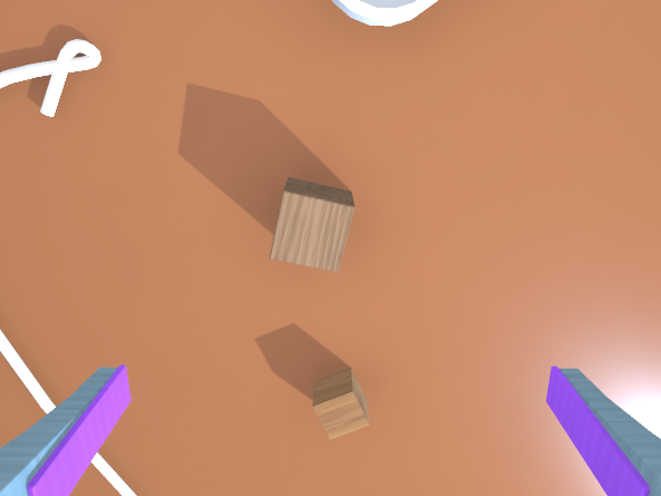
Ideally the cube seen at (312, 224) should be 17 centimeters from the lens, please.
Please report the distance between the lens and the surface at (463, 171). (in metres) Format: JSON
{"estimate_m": 0.227}
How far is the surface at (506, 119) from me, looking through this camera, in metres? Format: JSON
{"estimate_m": 0.22}
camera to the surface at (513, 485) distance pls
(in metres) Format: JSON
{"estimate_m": 0.287}
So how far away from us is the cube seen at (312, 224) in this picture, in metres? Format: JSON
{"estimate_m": 0.204}
